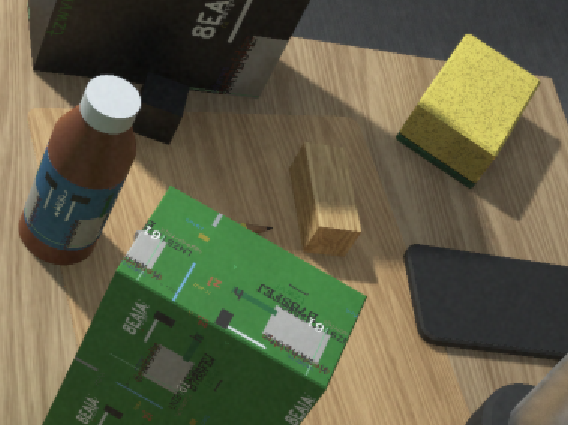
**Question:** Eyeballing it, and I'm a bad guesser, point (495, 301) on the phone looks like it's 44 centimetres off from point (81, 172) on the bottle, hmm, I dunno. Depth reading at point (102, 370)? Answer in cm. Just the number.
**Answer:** 64.5

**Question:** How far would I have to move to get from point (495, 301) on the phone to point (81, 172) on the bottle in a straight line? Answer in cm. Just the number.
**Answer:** 30.6

